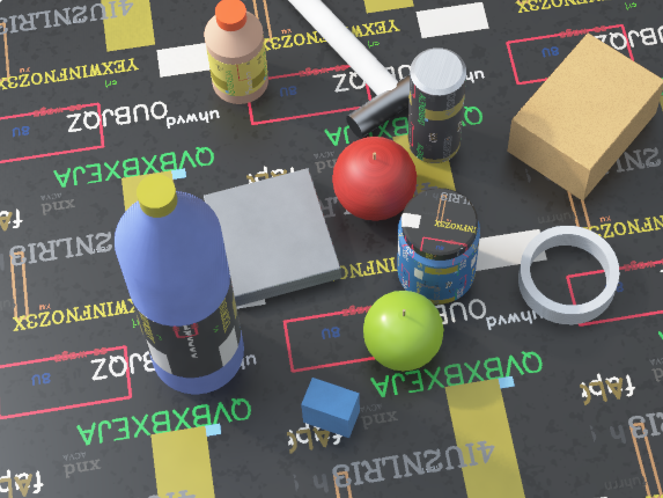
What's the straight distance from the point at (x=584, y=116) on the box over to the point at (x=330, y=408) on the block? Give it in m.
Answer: 0.38 m.
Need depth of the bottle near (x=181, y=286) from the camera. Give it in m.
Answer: 1.26 m.
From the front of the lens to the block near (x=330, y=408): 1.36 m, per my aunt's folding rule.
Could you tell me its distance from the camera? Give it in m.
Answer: 1.36 m.
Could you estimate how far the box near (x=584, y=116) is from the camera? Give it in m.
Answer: 1.47 m.
